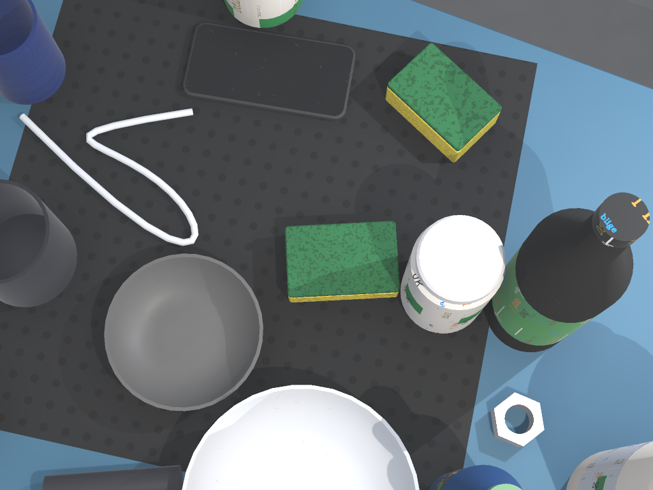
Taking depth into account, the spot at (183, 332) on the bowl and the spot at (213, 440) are 4 inches apart.
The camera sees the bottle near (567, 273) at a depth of 28 inches.
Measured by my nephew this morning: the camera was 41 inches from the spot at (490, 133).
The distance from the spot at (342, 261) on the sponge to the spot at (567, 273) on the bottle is 11 inches.
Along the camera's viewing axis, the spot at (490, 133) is 41 inches out.
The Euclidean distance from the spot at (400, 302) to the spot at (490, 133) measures 8 inches.
